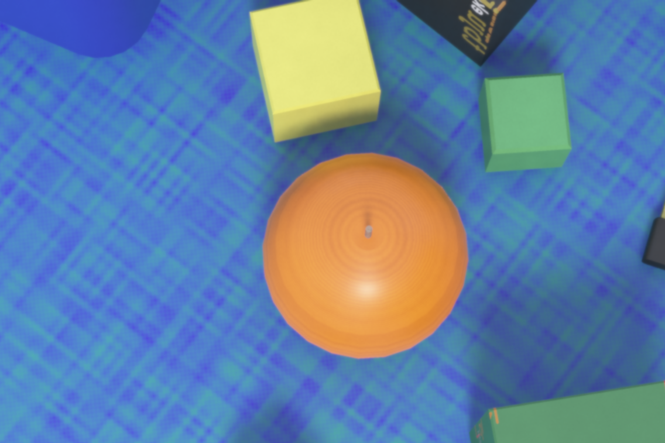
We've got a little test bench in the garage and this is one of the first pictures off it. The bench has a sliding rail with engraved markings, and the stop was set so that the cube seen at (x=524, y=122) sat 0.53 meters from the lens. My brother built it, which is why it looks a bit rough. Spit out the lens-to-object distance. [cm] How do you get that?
Depth ≈ 53.0 cm (your figure)
There's nothing to calculate: the depth is 53.0 cm.
